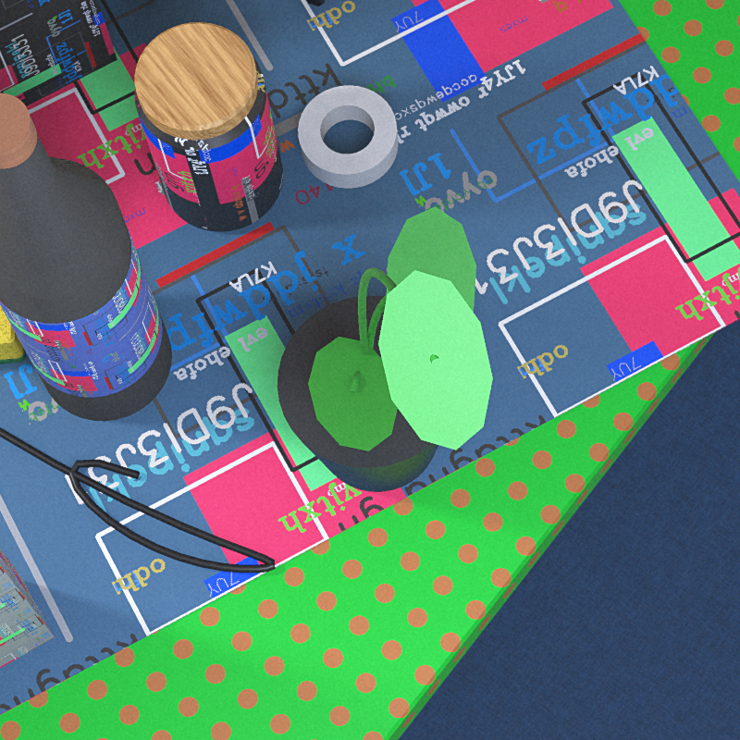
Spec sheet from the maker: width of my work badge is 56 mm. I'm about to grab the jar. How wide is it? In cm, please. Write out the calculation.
Depth ~ 127.1 cm
Edges: (149, 146), (269, 106)
Size in pixels = sqrt((269 - 149)**2 + (146 - 106)**2) = 126 px
Focal length ~ 2330 px
Real size = depth * size in pixels / focal length = 127.1 * 126 / 2330 = 6.9 cm
